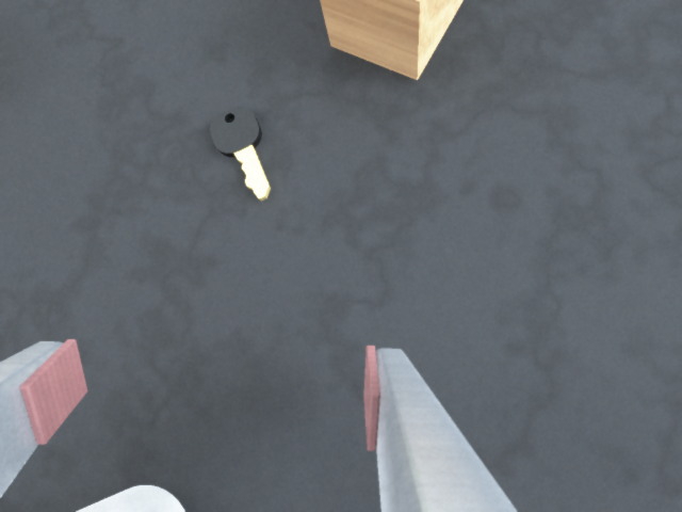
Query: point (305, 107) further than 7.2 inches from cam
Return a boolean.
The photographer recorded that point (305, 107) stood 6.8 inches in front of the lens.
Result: False.
